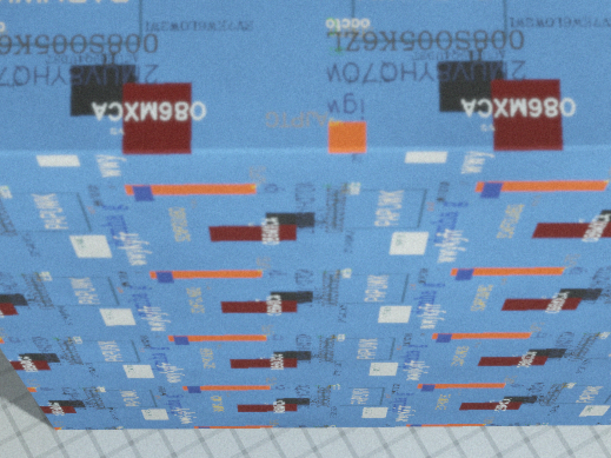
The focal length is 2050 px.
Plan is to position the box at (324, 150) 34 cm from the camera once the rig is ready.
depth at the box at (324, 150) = 39 cm
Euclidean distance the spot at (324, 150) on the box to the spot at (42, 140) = 5 cm
